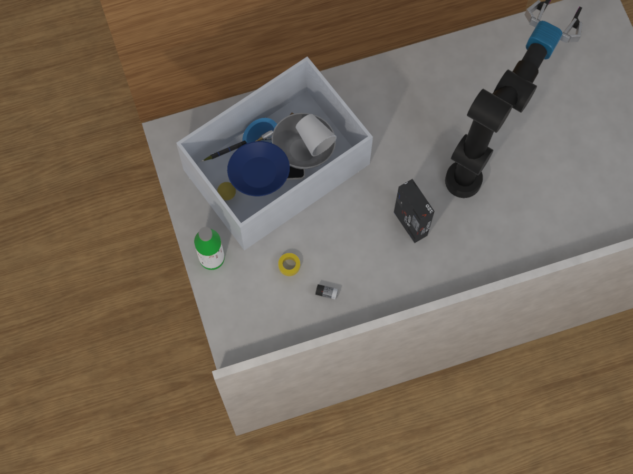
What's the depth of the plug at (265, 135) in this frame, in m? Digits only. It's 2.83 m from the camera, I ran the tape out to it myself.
2.83
